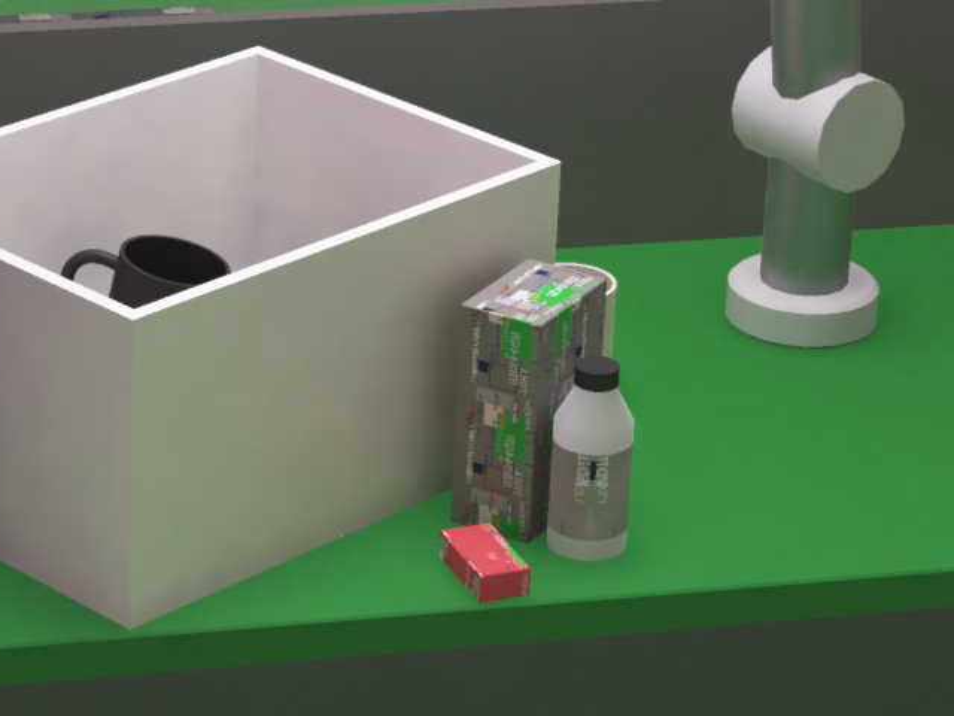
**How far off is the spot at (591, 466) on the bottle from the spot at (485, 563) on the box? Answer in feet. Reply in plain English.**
It comes to 0.3 feet.

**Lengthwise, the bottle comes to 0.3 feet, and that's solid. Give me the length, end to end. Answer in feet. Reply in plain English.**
0.3 feet end to end.

